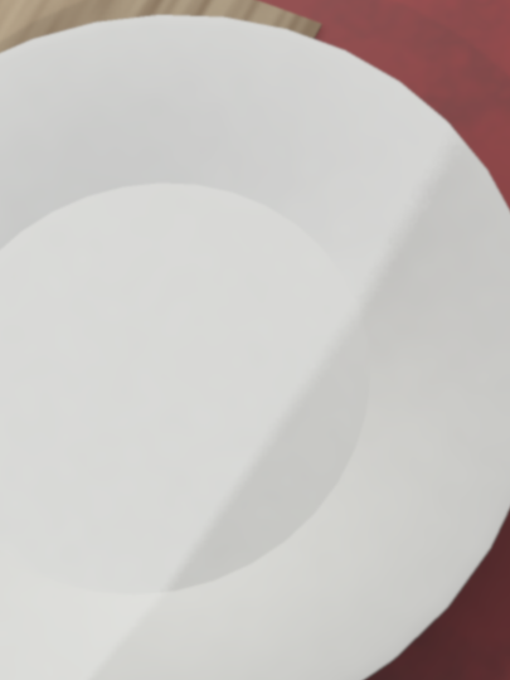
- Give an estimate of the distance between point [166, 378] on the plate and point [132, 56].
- 81 mm
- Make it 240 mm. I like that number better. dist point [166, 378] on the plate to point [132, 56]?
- 81 mm
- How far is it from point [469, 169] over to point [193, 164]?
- 67 mm
